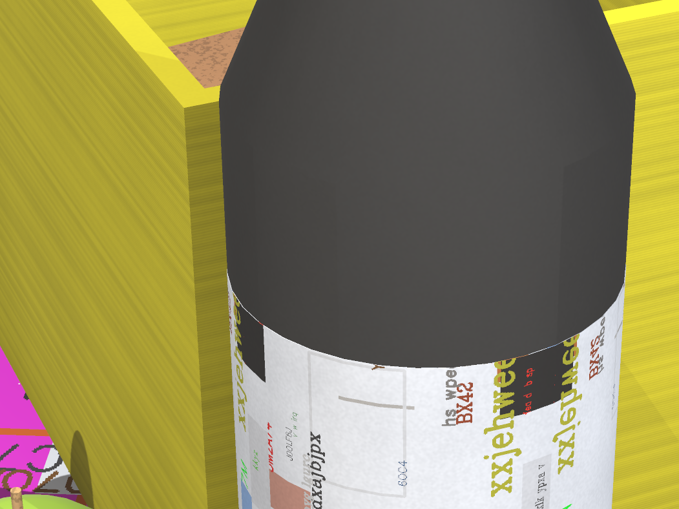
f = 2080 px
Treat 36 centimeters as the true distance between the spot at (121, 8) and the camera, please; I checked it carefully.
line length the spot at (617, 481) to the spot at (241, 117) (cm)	15
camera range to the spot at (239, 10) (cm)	66
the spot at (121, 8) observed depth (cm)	36
